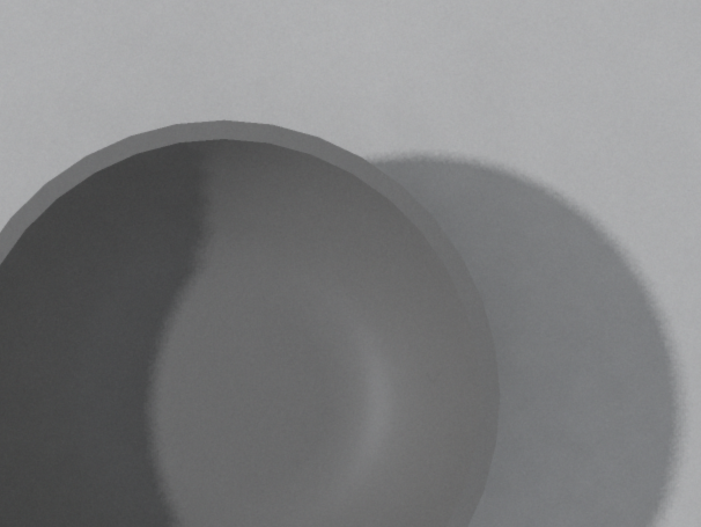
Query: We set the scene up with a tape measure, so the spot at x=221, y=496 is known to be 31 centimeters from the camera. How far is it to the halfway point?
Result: 15.5 centimeters
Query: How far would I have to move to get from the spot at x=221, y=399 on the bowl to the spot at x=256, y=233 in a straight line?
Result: 2.6 centimeters
